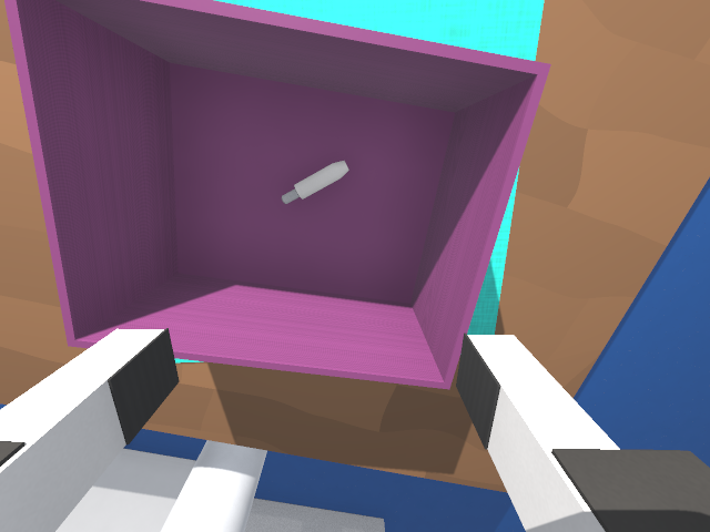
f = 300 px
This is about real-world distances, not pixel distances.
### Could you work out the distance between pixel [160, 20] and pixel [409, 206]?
Approximately 142 mm.

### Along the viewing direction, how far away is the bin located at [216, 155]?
Maybe 180 mm.

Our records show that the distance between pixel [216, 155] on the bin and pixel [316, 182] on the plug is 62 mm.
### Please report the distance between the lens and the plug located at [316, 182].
That's 176 mm.

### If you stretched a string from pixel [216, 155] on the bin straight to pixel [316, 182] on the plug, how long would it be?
I'll go with the given 62 mm.

